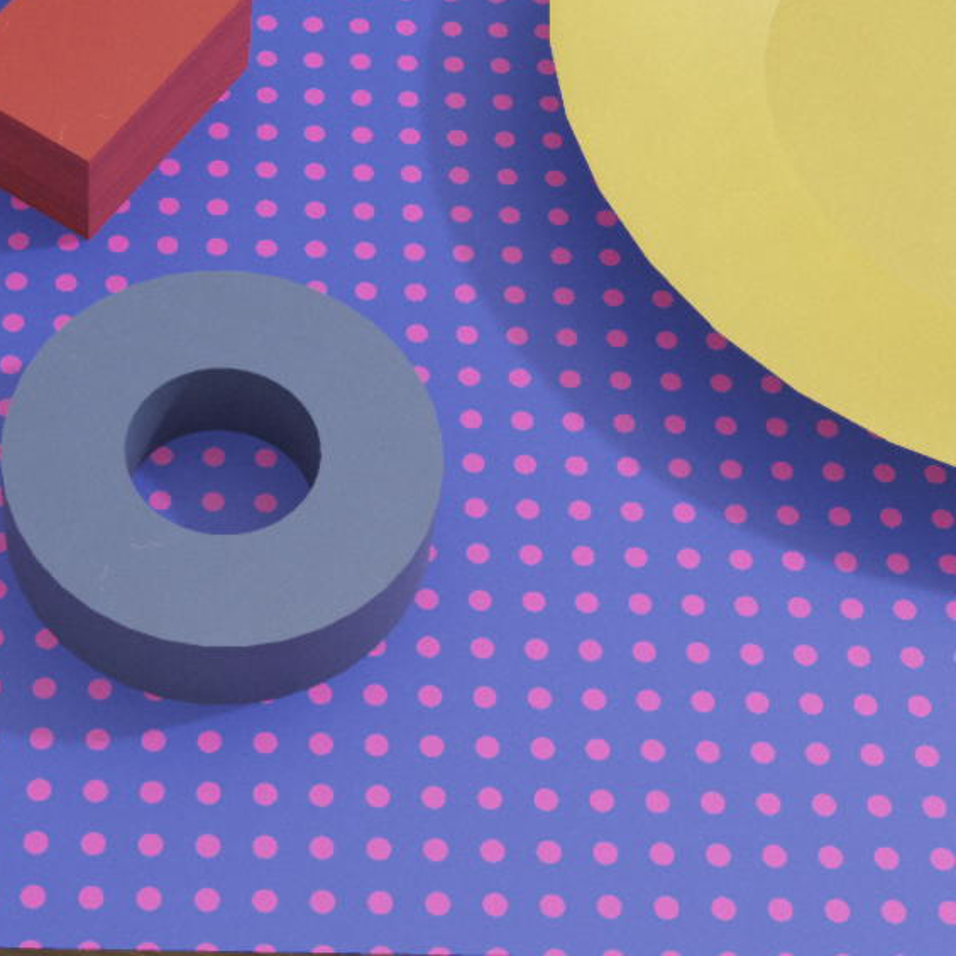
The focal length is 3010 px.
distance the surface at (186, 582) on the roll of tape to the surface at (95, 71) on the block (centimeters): 10.2
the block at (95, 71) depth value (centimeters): 53.2
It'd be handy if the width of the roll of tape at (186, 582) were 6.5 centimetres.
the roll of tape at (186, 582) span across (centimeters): 7
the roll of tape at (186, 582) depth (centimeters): 47.2
